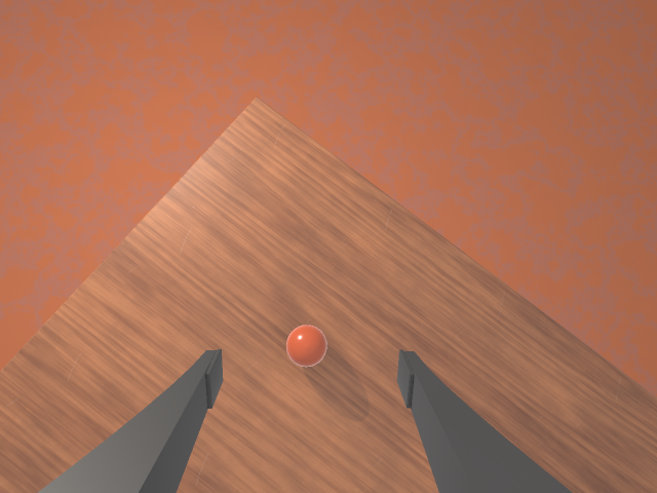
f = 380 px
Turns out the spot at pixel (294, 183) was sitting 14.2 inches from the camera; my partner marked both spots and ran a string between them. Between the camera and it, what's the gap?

14.2 inches

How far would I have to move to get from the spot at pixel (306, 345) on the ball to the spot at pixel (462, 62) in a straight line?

43.1 inches

